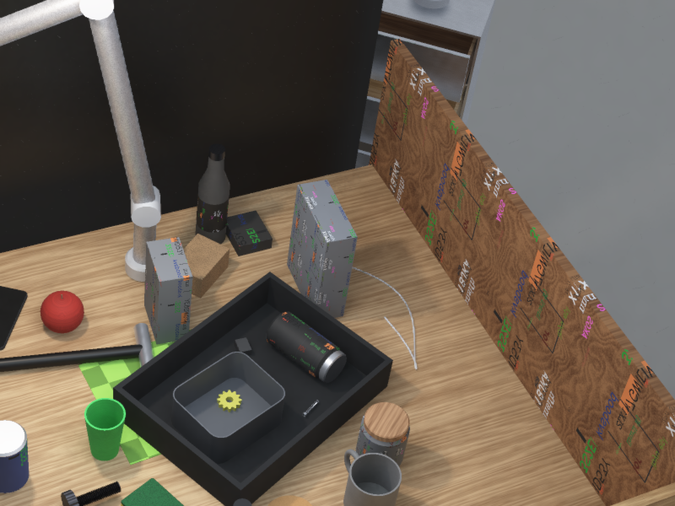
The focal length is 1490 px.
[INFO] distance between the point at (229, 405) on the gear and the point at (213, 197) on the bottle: 1.4 ft
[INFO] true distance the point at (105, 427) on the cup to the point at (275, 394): 1 ft
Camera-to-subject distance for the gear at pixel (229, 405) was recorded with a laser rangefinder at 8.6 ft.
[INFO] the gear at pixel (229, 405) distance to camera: 8.6 ft
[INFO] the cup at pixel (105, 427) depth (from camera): 8.3 ft
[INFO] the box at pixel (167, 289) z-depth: 8.6 ft
